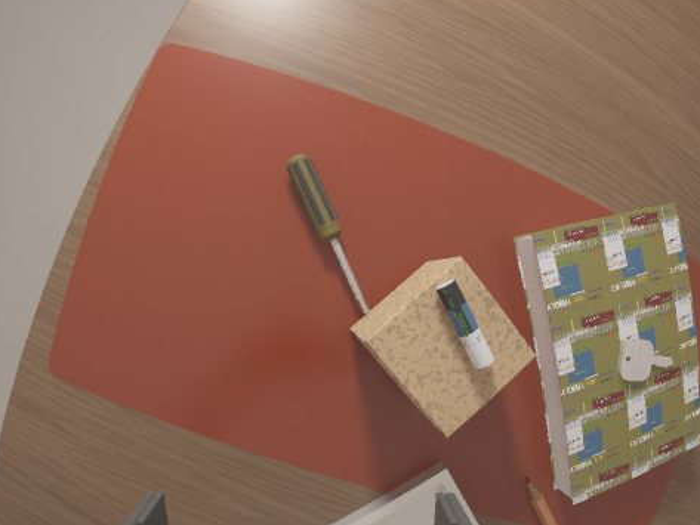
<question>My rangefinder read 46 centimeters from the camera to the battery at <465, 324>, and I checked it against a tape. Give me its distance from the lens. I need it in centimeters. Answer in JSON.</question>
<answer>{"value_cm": 46}</answer>
